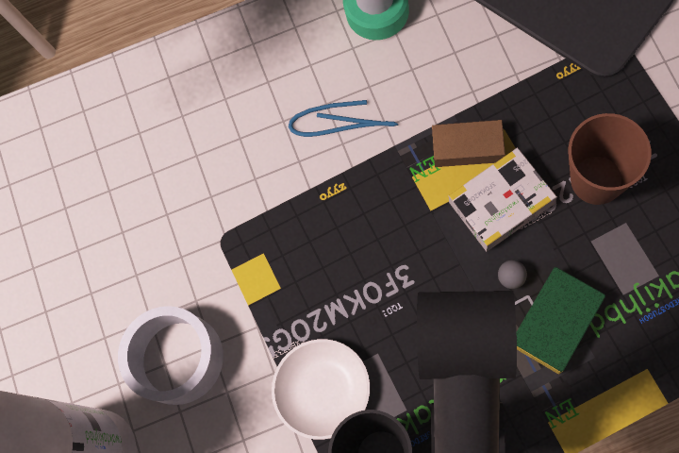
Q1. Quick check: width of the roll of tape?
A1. 0.1 metres

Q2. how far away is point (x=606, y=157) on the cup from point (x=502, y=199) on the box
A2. 0.13 metres

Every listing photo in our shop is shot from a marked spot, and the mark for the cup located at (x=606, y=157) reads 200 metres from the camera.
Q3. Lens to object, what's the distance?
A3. It looks closer to 0.96 metres, so I'd double-check that 200 metres.

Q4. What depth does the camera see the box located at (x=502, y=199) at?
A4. 0.94 metres

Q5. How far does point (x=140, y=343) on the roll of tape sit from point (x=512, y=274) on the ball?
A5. 0.39 metres

